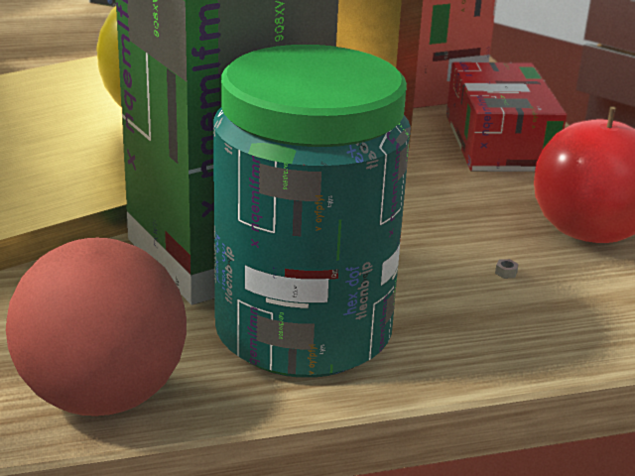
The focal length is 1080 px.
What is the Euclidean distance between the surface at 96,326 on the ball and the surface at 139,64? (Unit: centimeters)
I'd say 14cm.
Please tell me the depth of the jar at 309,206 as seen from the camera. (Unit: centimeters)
Its depth is about 39.3cm.
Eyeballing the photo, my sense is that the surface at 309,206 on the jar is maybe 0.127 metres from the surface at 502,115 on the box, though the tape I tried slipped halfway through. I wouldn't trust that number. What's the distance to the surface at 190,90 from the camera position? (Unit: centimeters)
The surface at 190,90 sits about 43.1cm away.
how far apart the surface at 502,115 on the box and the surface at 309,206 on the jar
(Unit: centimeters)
23.6cm or so.
